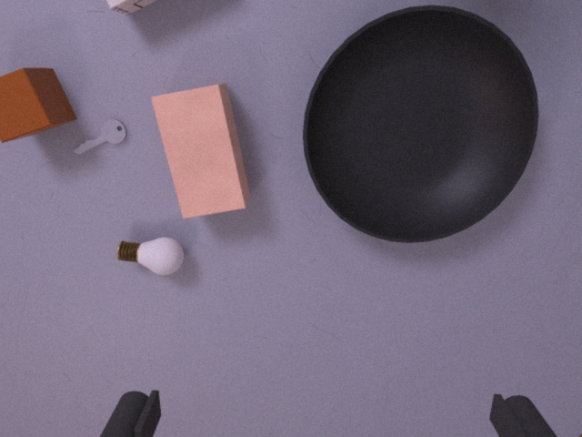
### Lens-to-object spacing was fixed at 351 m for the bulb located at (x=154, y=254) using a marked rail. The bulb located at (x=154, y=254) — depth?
351 m can't be right. It looks like about 351 millimetres.

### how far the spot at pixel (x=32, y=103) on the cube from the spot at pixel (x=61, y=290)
Approximately 173 millimetres.

